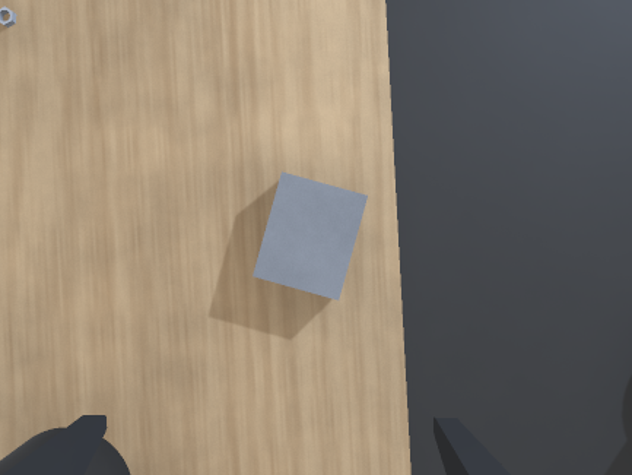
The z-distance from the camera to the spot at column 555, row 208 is 35.1 centimeters.
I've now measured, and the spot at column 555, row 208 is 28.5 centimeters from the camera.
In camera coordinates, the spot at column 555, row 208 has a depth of 28.5 centimeters.
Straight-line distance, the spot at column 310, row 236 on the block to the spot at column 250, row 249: 3.7 centimeters.
